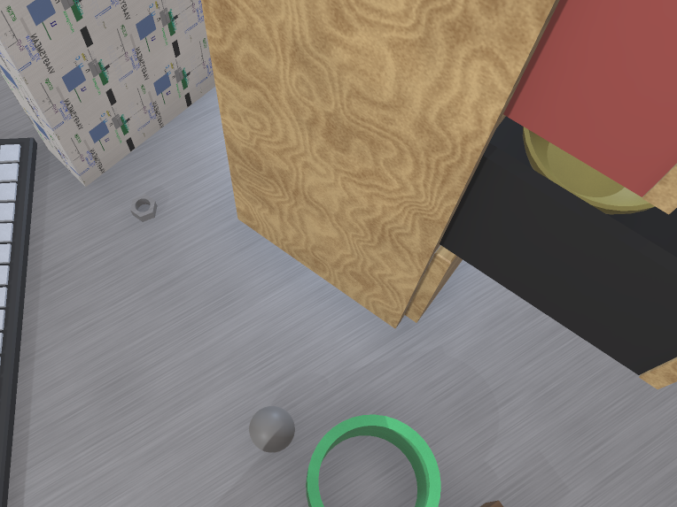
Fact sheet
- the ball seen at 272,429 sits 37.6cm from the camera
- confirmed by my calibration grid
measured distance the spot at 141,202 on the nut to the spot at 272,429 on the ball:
18.3cm
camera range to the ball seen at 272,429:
37.6cm
